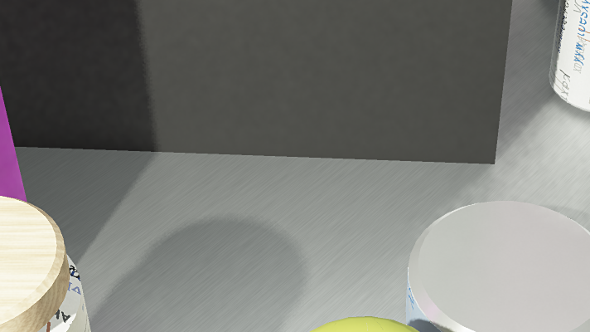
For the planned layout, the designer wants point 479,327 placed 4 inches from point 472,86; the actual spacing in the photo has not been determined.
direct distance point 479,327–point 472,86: 5 inches.
